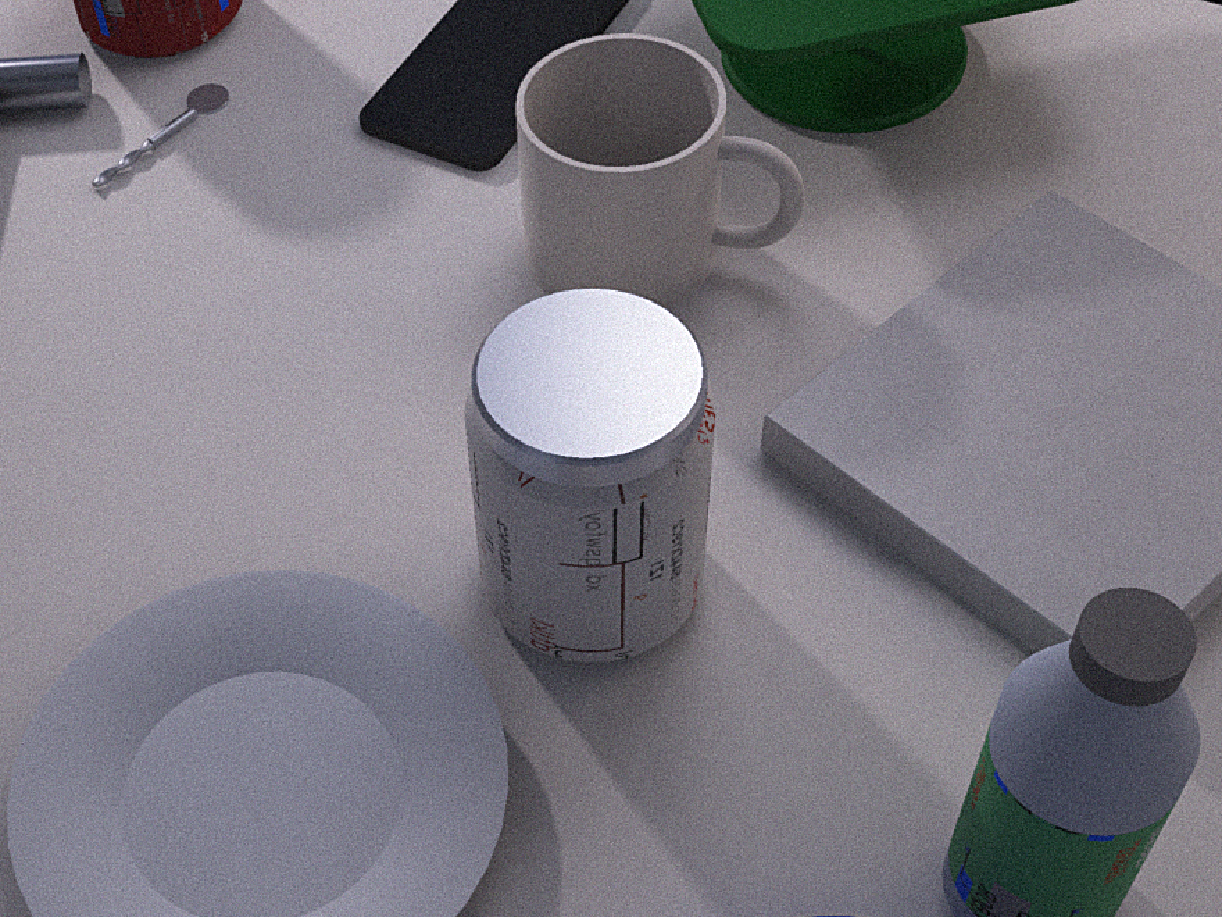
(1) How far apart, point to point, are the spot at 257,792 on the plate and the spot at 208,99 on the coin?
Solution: 0.395 meters
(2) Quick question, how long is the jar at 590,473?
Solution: 0.14 meters
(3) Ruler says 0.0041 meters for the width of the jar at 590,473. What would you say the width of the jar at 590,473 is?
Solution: It looks closer to 0.082 meters, so I'd double-check that 0.0041 meters.
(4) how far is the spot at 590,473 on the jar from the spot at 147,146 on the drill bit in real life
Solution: 0.381 meters
